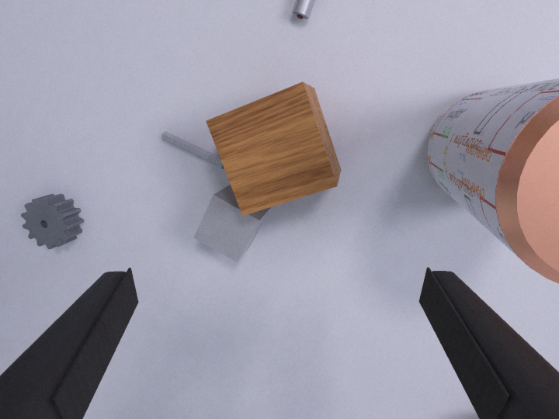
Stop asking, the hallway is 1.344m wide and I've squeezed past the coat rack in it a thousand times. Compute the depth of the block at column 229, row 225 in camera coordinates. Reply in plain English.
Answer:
The depth is 0.226m.
